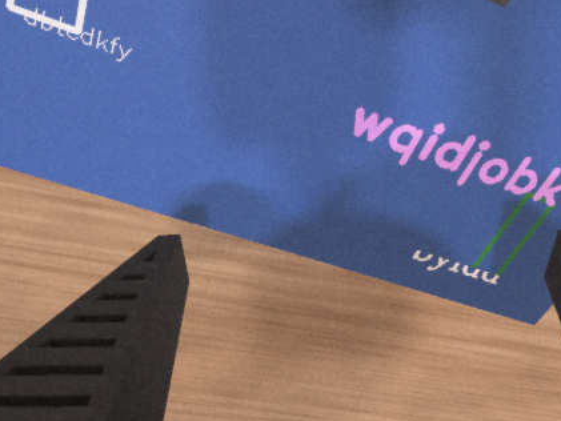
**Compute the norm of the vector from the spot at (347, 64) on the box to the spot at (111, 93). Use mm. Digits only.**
53

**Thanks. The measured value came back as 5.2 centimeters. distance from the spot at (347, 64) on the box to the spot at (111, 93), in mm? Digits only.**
52

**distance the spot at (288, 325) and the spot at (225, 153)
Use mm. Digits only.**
181

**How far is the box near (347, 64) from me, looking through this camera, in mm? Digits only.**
123

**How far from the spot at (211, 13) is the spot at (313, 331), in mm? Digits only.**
215

